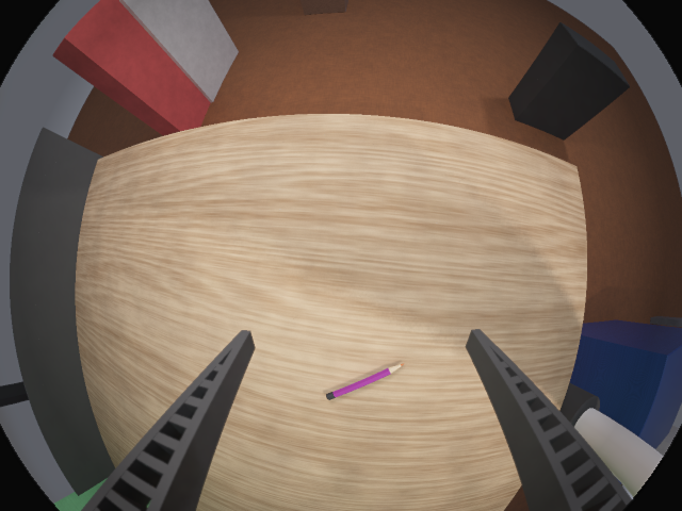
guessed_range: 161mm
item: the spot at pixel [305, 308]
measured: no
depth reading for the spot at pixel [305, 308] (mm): 224
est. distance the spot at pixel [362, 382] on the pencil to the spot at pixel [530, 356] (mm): 198
